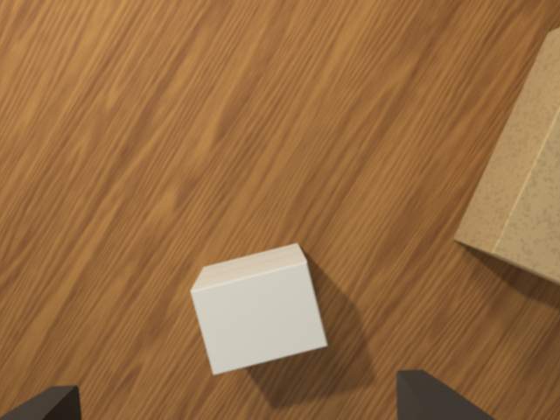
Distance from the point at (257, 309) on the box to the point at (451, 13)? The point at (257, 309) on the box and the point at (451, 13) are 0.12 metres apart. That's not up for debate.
0.12 metres
